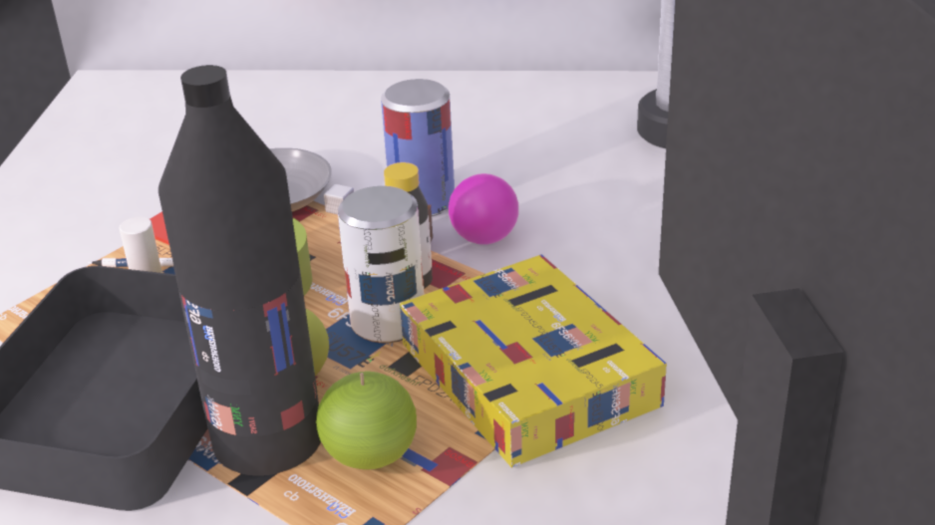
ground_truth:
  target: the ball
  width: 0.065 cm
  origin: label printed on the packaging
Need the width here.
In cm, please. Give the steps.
0.065 cm can't be right, so I'll go by the picture.
Distance from the camera ~ 118.8 cm
Edges: (458, 234), (508, 184)
Apparent size = sqrt((508 - 458)**2 + (234 - 184)**2) = 71 px
Focal length ~ 1280 px
Real size = distance from the camera * apparent size / focal length = 118.8 * 71 / 1280 = 6.6 cm
